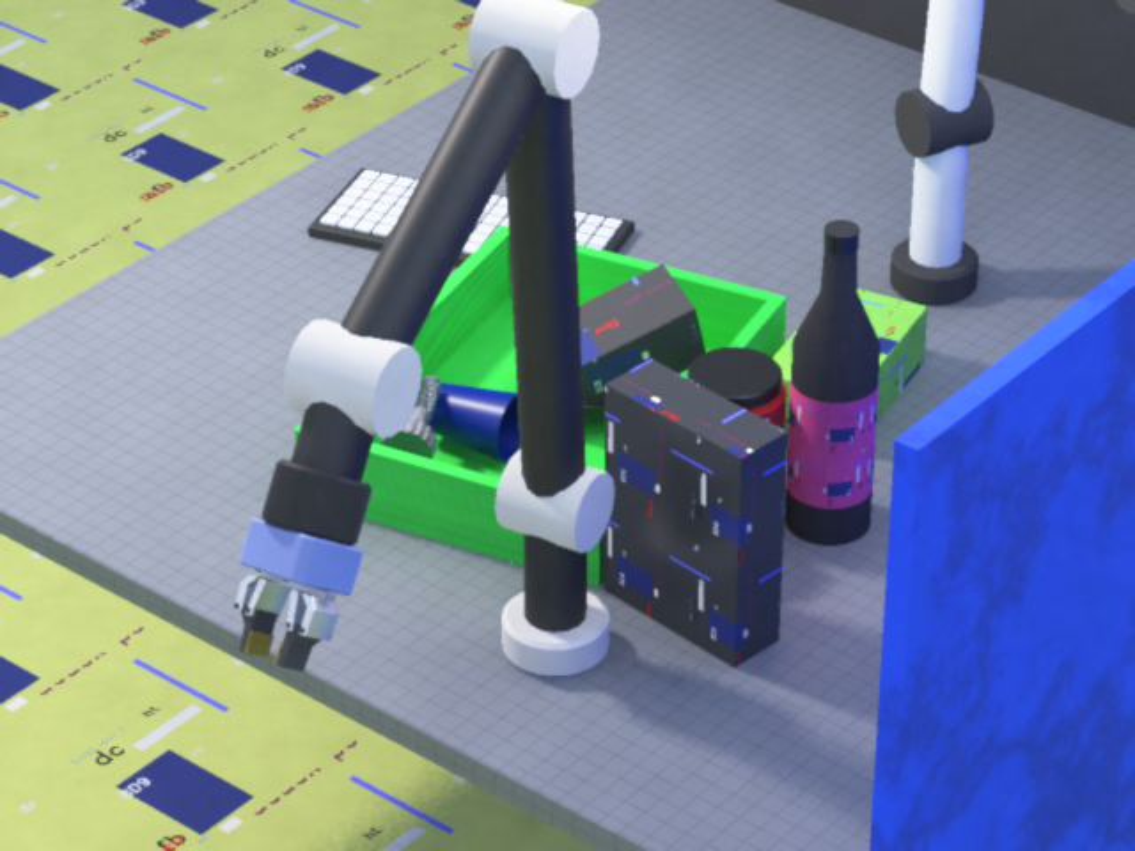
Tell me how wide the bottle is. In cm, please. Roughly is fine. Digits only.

7

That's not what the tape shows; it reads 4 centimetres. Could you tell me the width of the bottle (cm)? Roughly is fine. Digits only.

4

